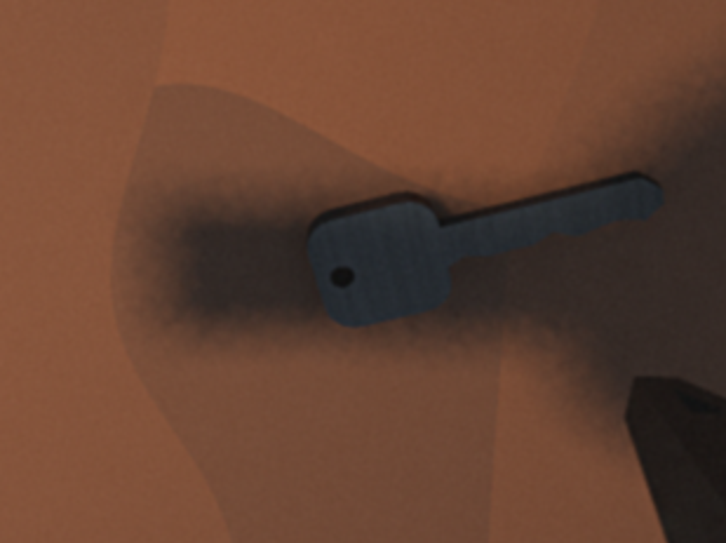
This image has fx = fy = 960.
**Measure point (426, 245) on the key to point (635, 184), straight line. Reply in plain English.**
Close to 3.2 centimeters.

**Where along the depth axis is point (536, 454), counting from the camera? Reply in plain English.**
Roughly 17.9 centimeters.

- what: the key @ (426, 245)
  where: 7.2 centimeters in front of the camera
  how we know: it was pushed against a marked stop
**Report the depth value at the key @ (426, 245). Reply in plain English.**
That's given as 7.2 centimeters.

